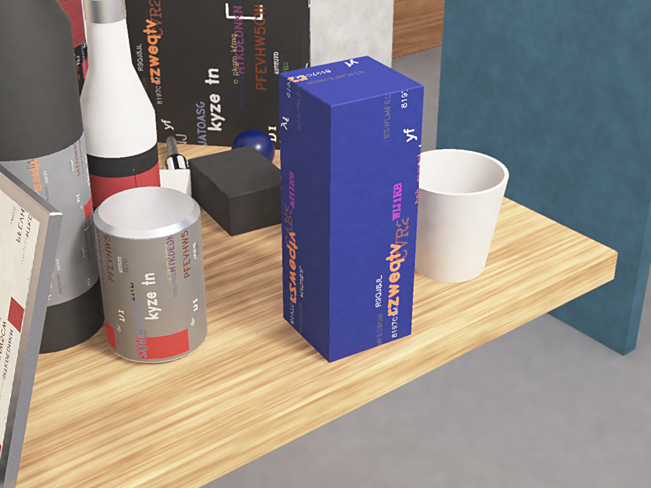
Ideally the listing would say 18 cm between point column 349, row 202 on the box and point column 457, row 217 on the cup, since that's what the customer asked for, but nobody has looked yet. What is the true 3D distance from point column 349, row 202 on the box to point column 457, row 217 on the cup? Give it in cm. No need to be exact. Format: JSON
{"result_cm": 14}

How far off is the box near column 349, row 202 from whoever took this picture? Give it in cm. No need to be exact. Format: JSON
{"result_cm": 71}

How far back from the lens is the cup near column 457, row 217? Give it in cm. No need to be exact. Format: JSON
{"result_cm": 83}

